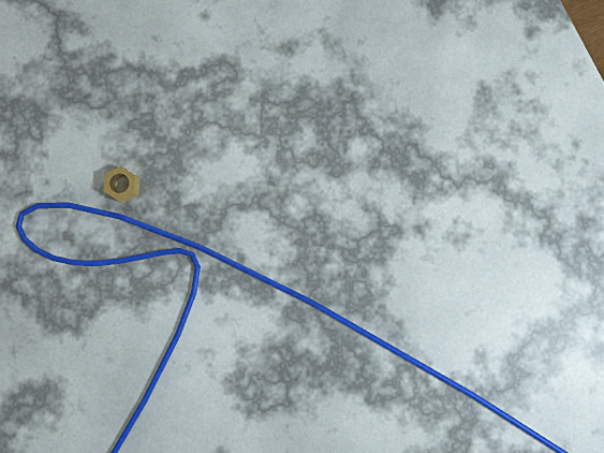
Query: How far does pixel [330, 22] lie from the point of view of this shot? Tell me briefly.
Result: Depth: 363mm.
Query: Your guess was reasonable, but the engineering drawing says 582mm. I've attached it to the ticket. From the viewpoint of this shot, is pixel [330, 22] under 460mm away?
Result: No.
